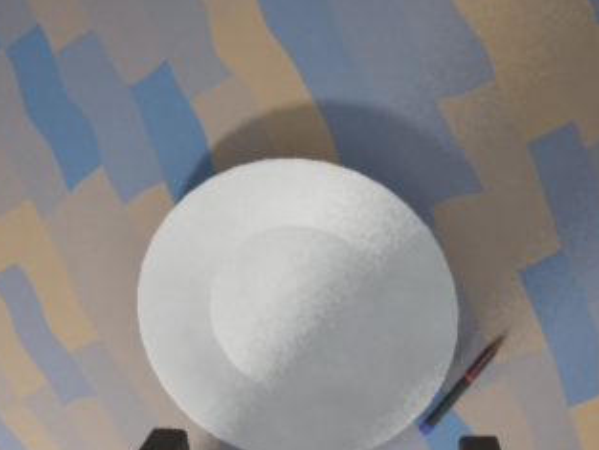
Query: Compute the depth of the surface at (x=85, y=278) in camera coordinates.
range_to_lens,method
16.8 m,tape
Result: About 16.8 inches, going by the photo. Is 16.8 m a typo?
